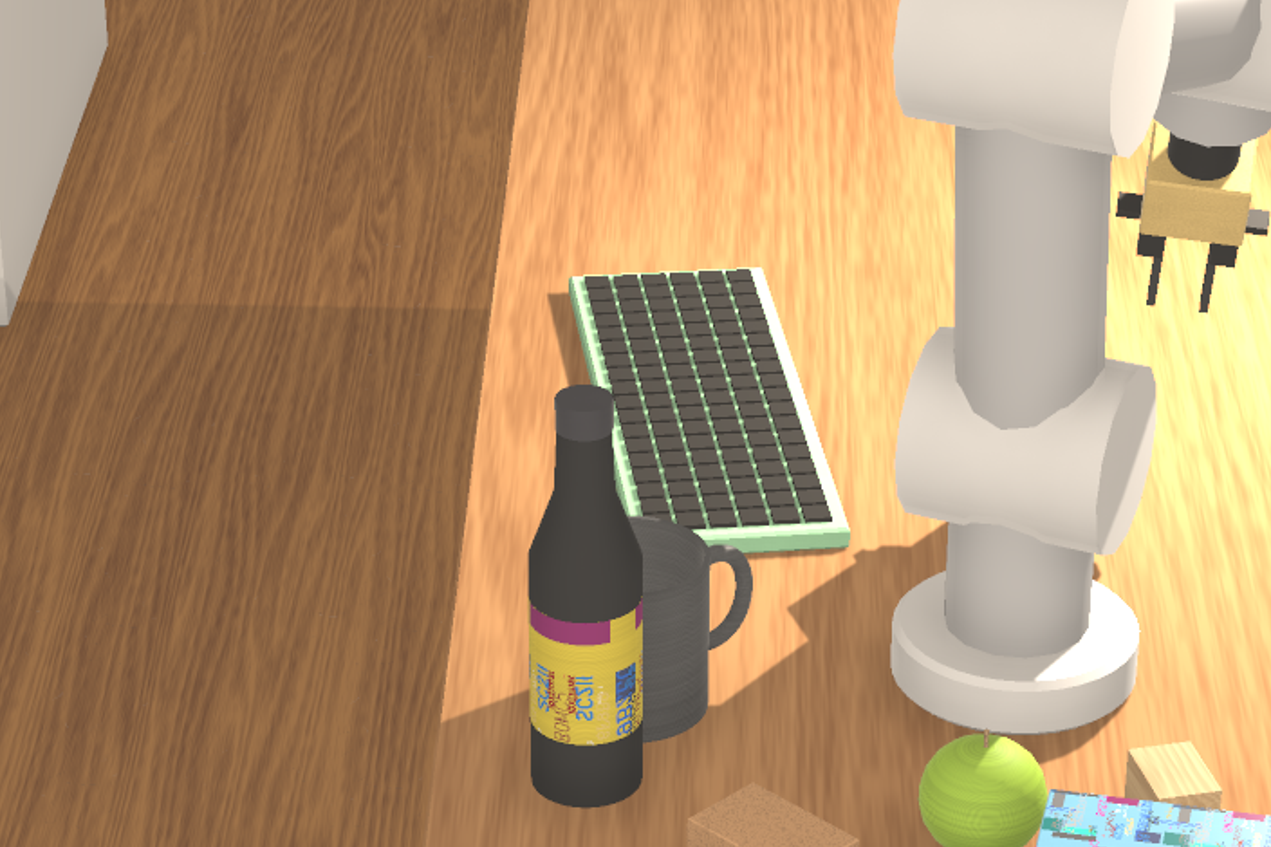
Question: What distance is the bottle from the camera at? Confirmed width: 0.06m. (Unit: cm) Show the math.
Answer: Real size ≈ 6.0 cm (as stated)
Endpoints: (528, 595), (641, 595)
Size in the image = 641 - 528 = 113 px
Focal length ≈ 3920 px
Depth = focal length * real size / size in the image = 3920 * 6.0 / 113 = 208.1 cm
